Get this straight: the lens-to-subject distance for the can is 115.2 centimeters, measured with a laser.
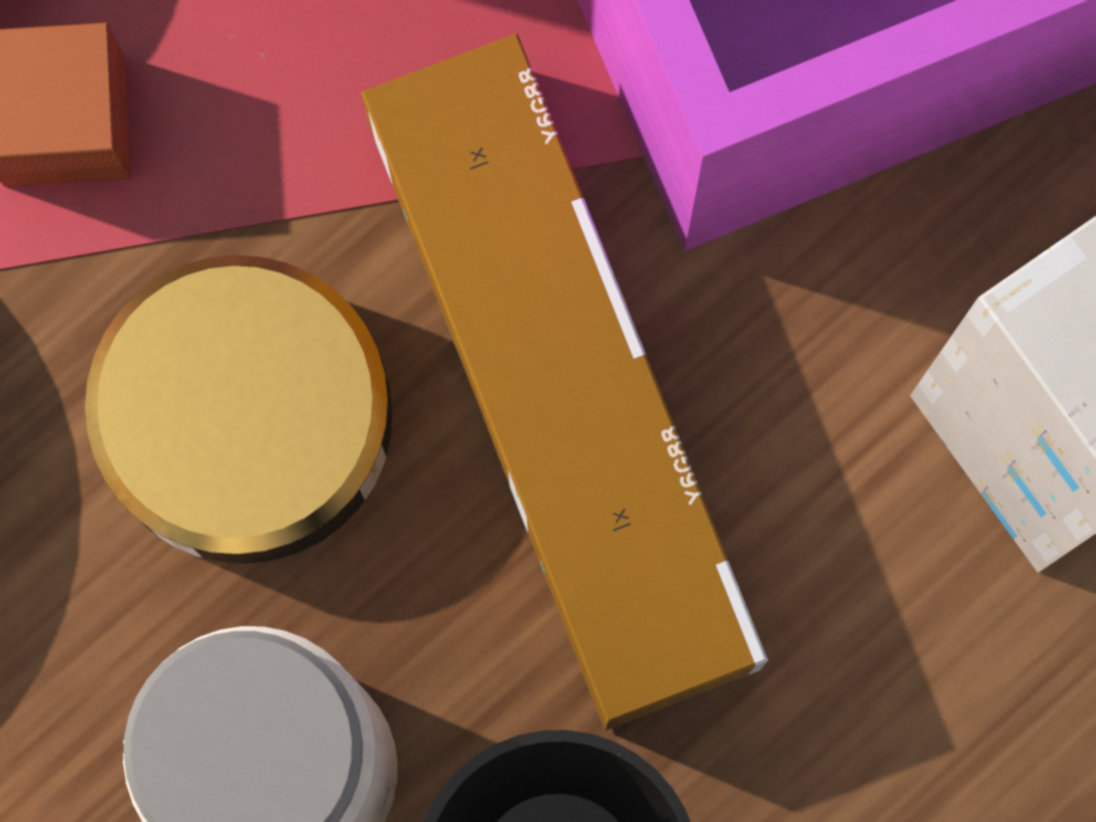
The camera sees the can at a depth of 115.2 centimeters.
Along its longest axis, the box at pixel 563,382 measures 24.9 centimeters.
